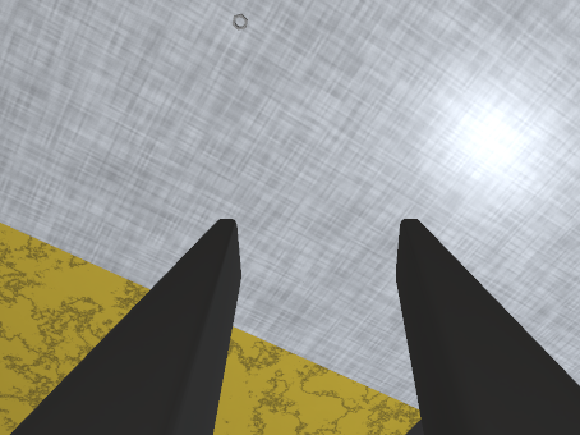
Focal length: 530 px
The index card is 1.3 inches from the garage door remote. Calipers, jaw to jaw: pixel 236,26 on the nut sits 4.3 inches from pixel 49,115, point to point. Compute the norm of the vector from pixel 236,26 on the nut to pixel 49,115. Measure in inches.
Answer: 4.3 inches
